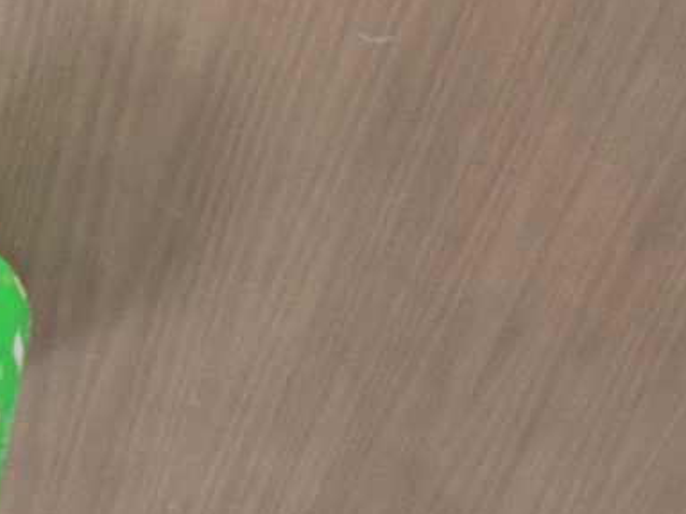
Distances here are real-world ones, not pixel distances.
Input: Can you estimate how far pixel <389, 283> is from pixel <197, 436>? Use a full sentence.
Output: A string stretched from pixel <197, 436> to pixel <389, 283> would measure 0.079 m.
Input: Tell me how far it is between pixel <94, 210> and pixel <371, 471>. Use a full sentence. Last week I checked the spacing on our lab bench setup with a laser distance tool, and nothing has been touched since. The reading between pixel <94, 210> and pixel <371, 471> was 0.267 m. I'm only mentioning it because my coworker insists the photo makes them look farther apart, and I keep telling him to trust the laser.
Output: A straight line from pixel <94, 210> to pixel <371, 471> would be 0.267 m long.
